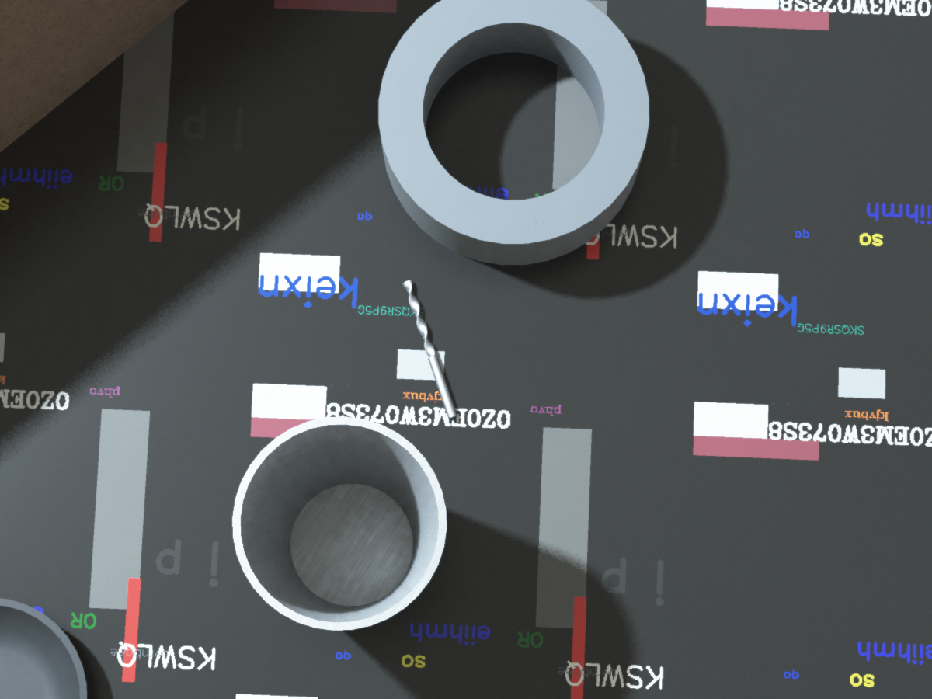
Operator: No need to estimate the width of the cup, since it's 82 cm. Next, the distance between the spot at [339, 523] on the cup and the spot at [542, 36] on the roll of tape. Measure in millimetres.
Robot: 223 millimetres.
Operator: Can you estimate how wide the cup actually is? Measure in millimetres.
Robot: I think there's been a mix-up: it looks like 82 millimetres, not 82 cm.
